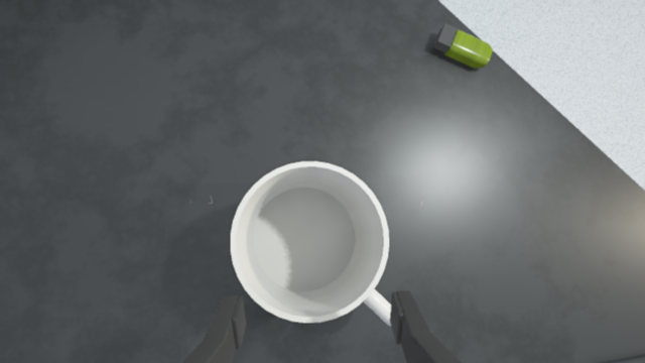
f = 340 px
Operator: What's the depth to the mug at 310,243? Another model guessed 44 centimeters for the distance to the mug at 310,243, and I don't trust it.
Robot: Relative to the camera, the mug at 310,243 sits at a depth of 28.3 centimeters.
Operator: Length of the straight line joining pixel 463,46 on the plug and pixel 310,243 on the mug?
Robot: Between pixel 463,46 on the plug and pixel 310,243 on the mug, the distance is 22.5 centimeters.
